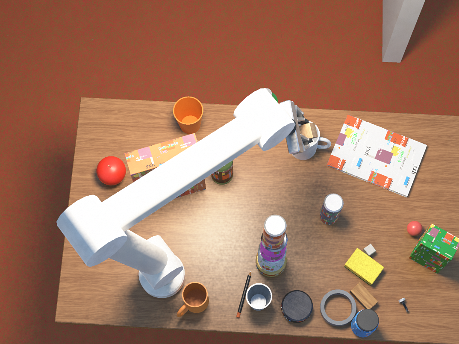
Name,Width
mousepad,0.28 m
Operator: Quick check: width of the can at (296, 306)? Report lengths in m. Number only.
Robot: 0.08
